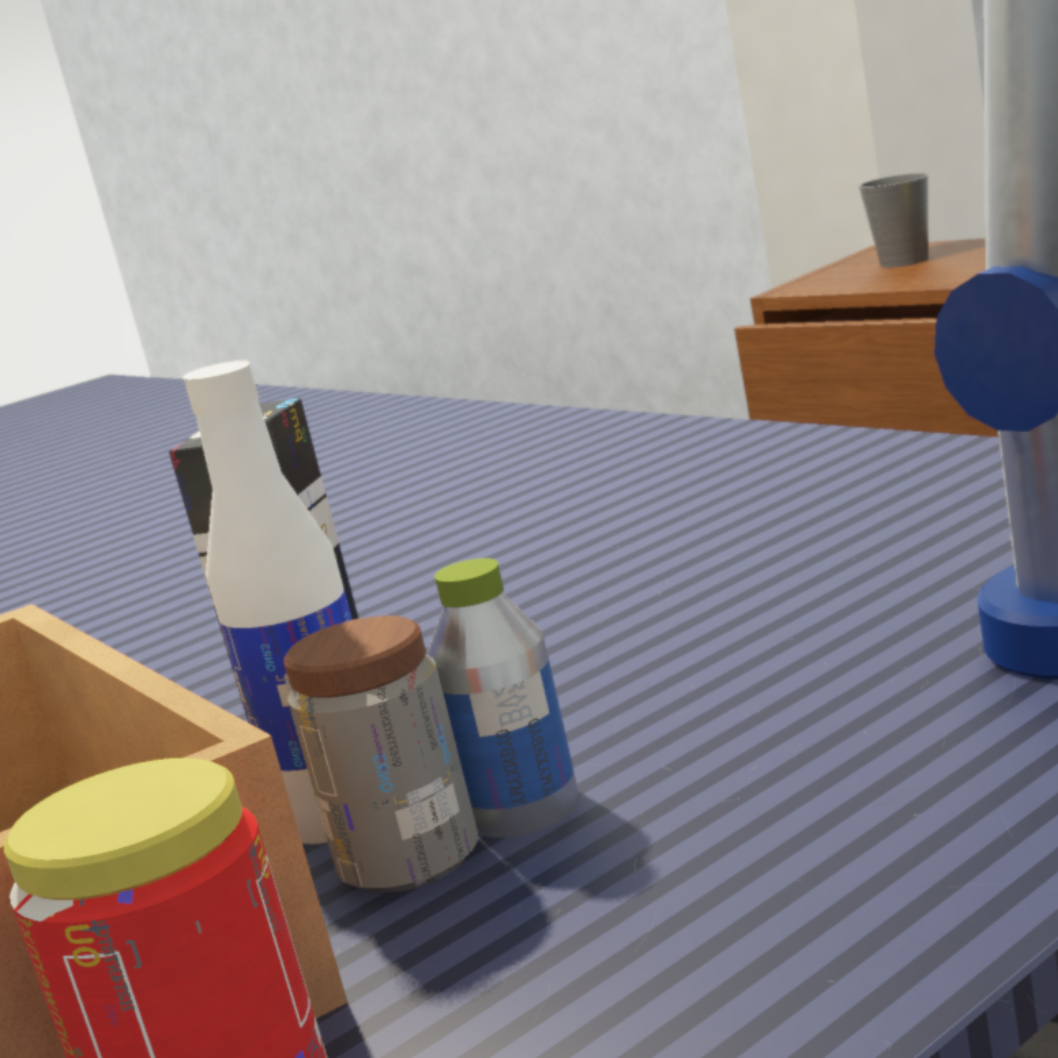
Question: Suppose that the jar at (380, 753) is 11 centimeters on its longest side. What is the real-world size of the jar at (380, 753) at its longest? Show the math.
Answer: Physical size: about 11.0 cm, as given
Answer: 11.0 cm
